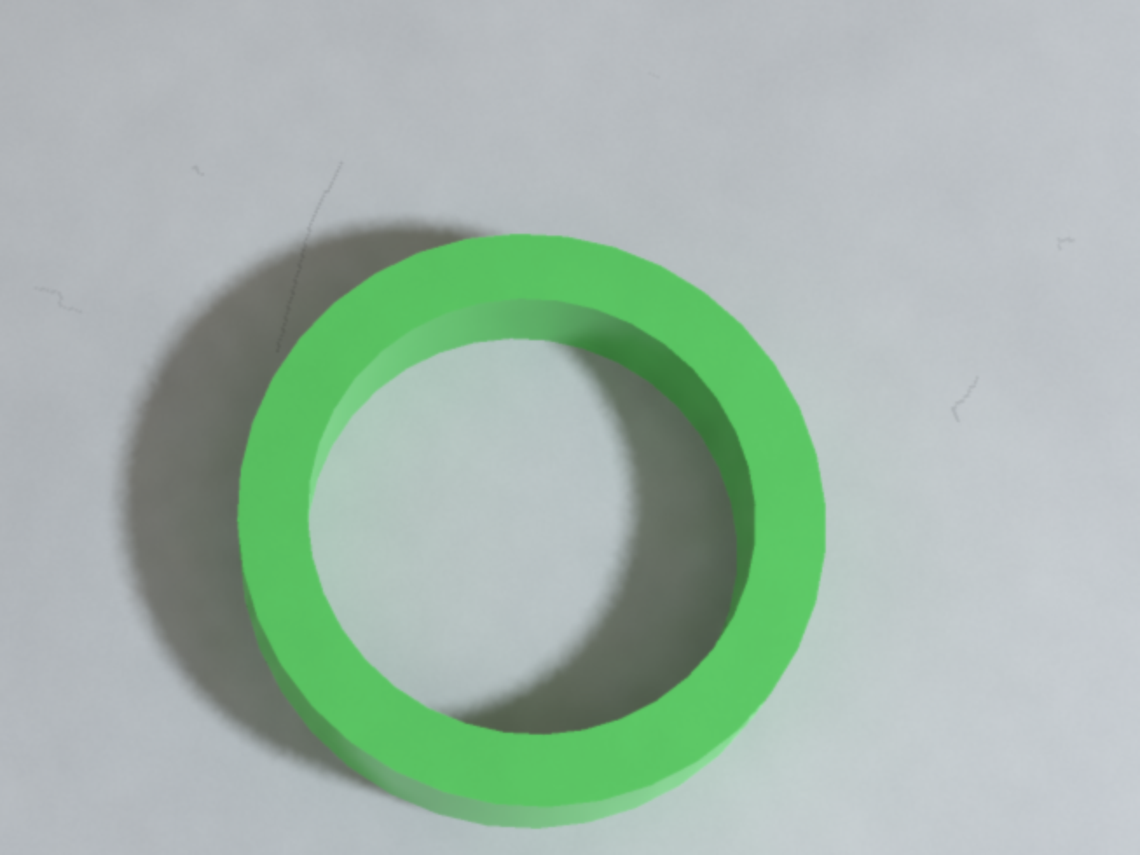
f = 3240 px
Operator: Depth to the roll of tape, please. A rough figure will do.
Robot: Depth: 57 centimeters.
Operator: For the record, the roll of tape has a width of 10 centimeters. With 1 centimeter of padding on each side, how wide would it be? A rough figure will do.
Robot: That would be 12 centimeters.
